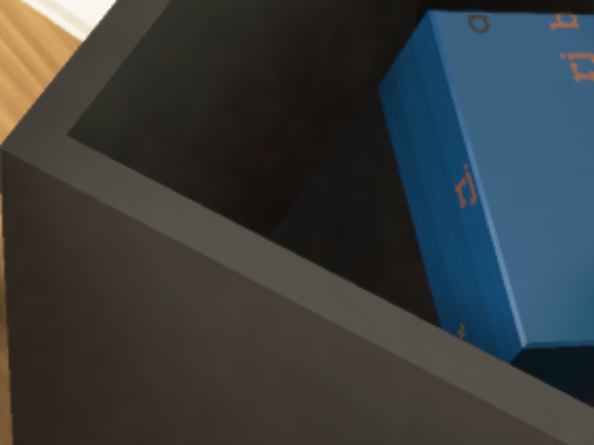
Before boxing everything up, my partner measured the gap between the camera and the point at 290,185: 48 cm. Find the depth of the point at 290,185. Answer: 48 cm
